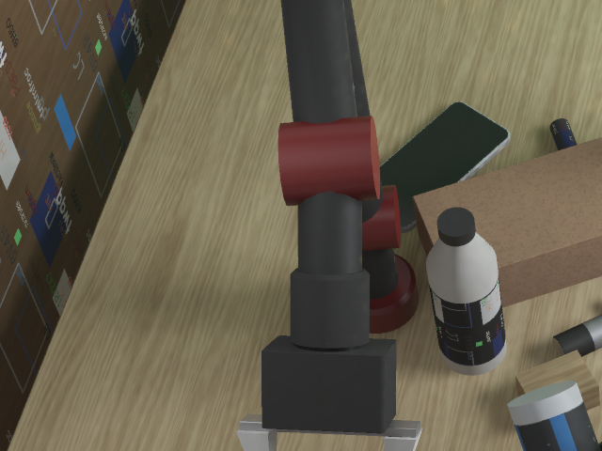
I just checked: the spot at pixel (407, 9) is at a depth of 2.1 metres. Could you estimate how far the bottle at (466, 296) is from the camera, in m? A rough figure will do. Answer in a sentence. Along the camera's viewing axis, the bottle at (466, 296) is 1.7 metres out.
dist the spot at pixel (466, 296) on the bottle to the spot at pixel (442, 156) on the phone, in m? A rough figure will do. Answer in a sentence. A string stretched from the spot at pixel (466, 296) on the bottle to the spot at pixel (442, 156) on the phone would measure 0.3 metres.
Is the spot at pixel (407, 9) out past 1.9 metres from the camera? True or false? true
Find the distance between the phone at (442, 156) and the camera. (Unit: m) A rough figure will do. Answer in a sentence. In camera coordinates, the phone at (442, 156) has a depth of 2 metres.
